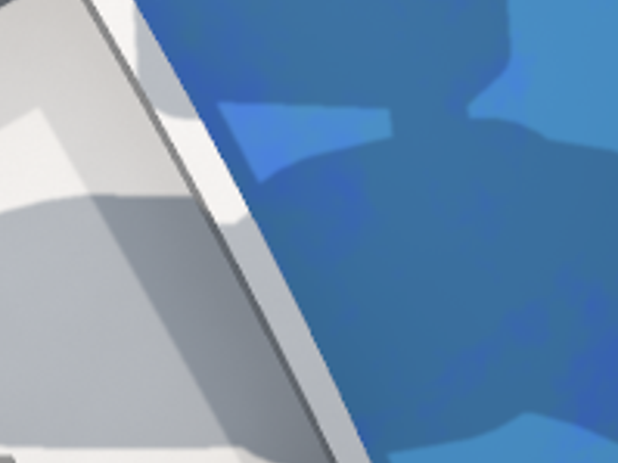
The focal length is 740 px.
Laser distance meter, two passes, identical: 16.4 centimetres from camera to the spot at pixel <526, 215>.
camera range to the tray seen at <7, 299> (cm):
12.9
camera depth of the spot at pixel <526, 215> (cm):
16.4
